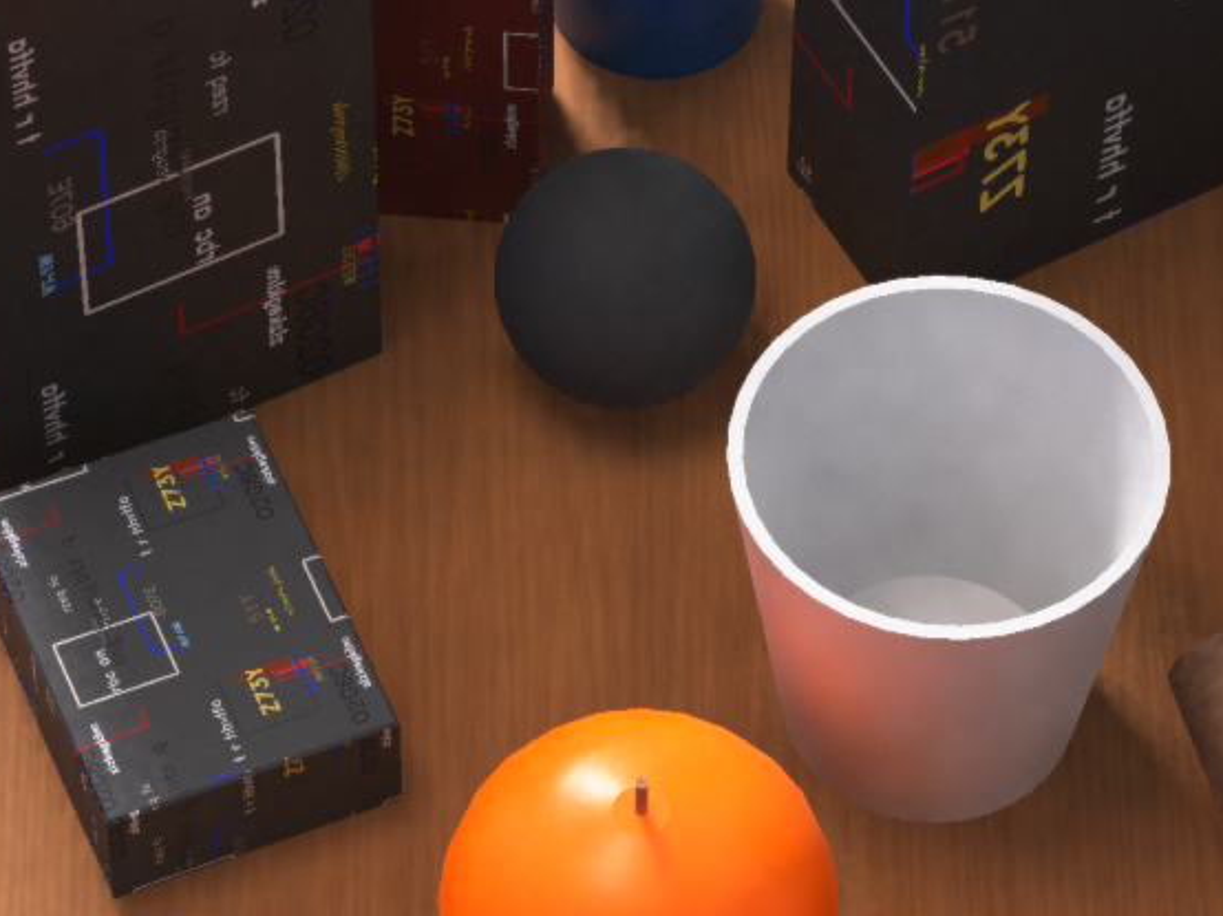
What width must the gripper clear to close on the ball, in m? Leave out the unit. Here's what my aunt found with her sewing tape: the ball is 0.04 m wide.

0.04

